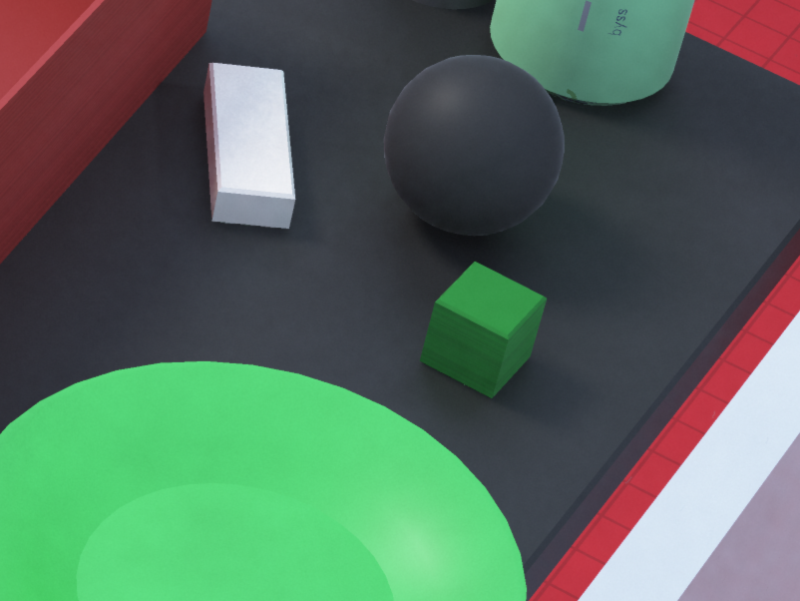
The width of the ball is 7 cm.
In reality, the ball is 7 cm wide.
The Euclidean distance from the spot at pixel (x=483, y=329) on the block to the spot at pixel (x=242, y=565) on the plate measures 14.5 cm.
